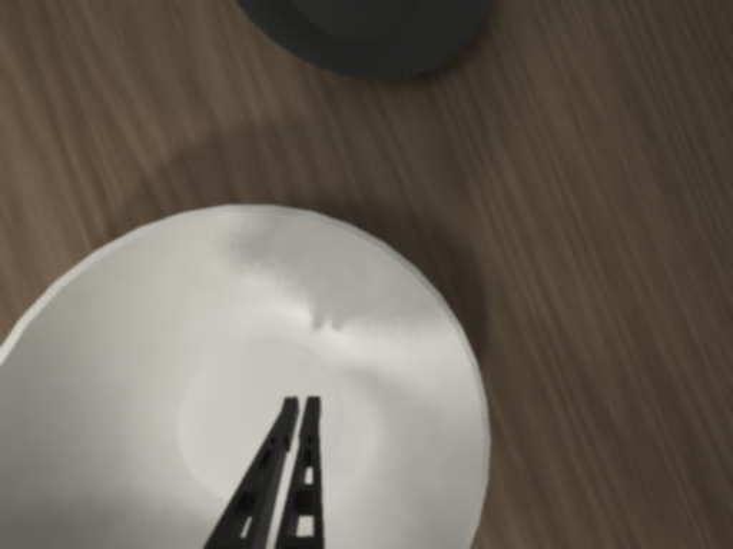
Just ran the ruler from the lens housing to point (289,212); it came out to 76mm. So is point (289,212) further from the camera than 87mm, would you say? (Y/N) N.
